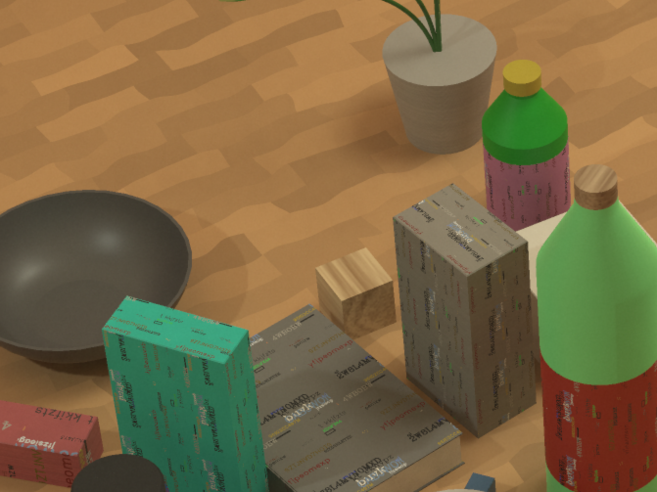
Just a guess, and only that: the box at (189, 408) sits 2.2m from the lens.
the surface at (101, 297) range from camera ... 2.8m
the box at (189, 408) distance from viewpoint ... 2.5m
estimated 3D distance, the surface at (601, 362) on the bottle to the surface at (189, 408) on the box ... 0.3m
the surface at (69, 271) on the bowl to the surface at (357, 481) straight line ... 0.4m
